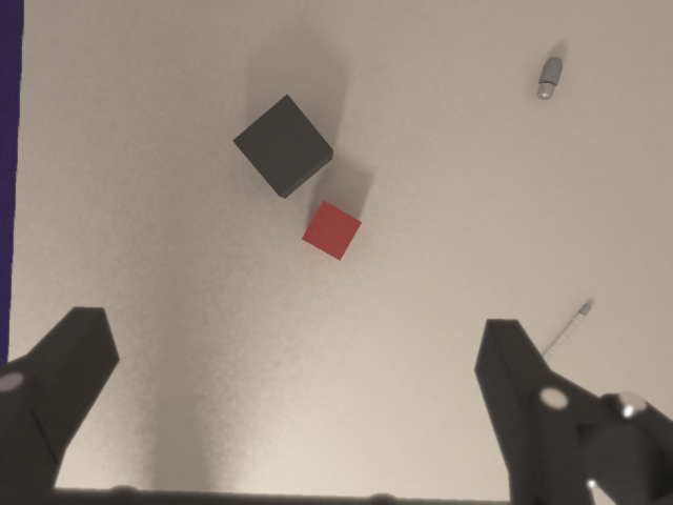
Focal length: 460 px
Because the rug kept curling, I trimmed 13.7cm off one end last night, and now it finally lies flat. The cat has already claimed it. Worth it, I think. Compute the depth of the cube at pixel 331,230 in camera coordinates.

41.2cm

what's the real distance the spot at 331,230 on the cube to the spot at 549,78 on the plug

24.9cm

